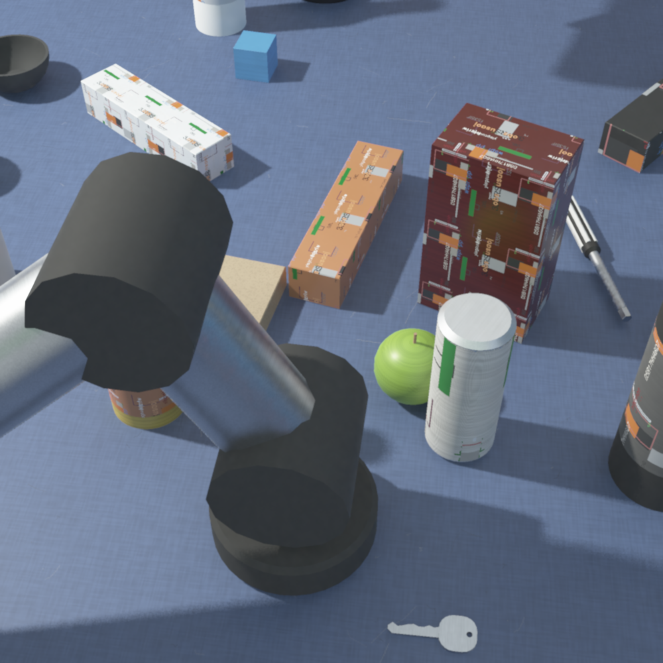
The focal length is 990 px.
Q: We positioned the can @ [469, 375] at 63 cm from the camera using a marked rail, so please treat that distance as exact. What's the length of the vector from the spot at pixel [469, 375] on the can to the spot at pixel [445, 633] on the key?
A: 16.1 cm
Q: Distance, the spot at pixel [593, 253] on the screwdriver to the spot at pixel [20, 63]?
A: I get 62.6 cm.
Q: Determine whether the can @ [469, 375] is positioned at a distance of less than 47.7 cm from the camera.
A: no
